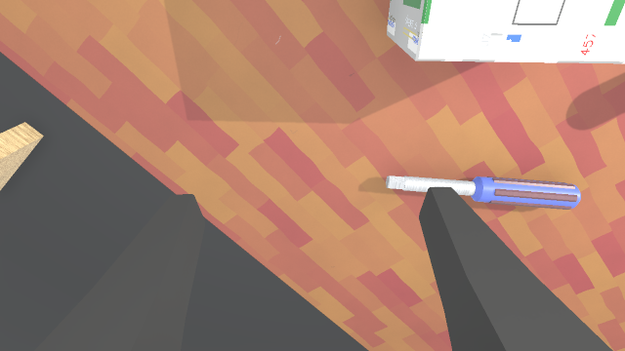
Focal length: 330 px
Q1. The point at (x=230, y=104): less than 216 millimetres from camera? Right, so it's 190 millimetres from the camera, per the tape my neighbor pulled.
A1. yep

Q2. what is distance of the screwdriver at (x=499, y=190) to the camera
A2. 193 millimetres

